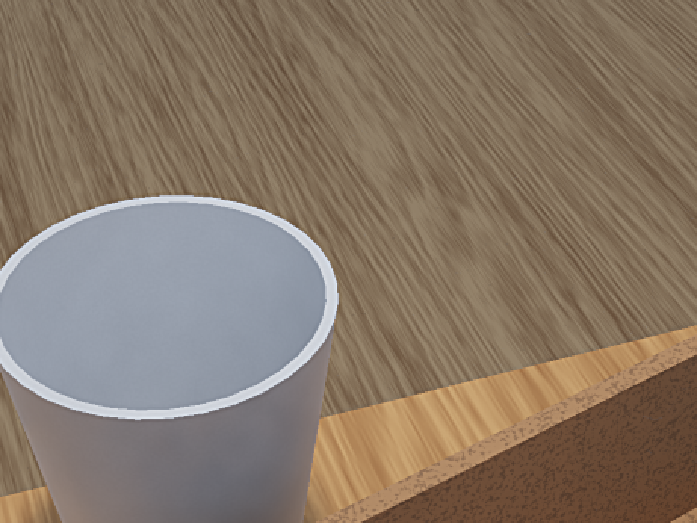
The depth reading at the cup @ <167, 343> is 43 cm.
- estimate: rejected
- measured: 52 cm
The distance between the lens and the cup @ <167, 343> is 52 cm.
